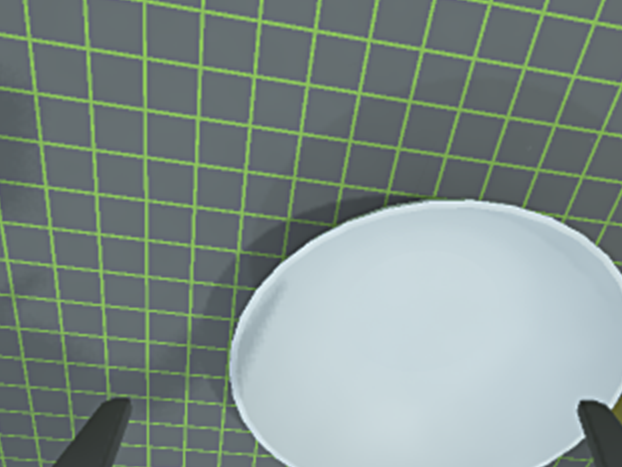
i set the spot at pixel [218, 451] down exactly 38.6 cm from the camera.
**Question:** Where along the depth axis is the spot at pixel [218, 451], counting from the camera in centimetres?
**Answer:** 38.6 cm

